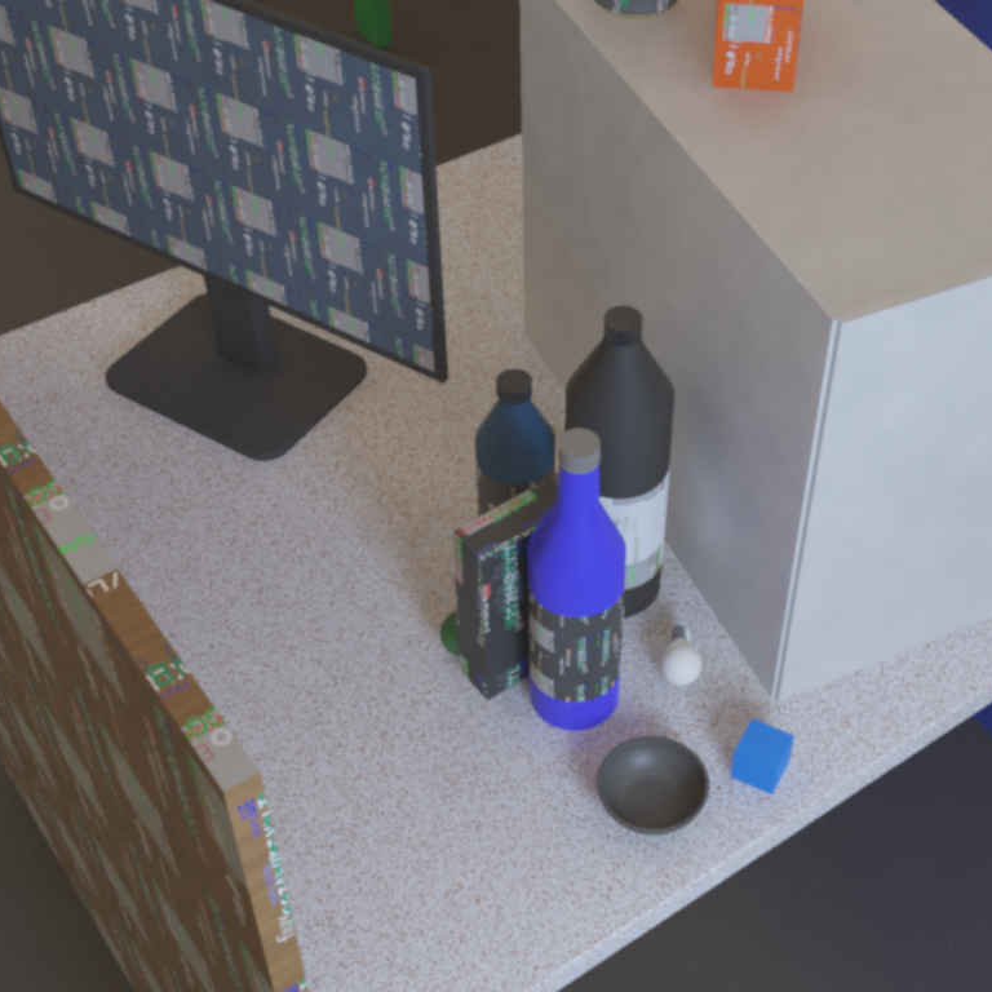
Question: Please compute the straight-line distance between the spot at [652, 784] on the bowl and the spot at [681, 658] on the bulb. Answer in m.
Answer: Estimated: 0.11 m.

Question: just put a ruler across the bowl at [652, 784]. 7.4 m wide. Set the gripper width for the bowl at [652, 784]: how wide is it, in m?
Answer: Roughly 0.09 m. The 7.4 m figure must have the wrong number or unit.

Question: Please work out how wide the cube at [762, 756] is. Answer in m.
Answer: 0.04 m, roughly.

